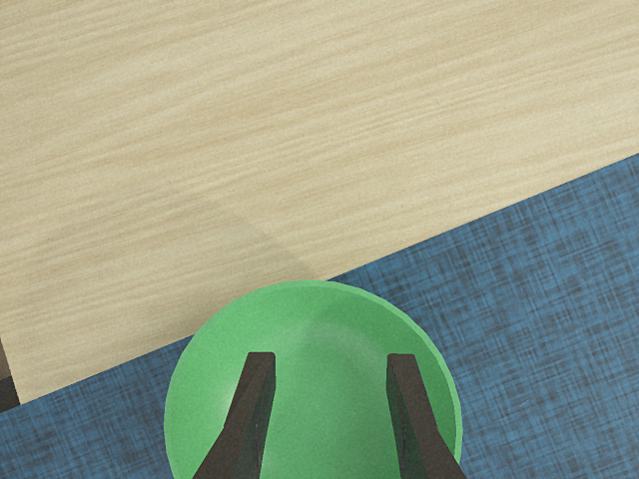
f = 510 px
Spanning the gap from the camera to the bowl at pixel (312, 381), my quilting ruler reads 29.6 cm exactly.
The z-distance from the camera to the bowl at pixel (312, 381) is 29.6 cm.
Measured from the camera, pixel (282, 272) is 30 cm away.
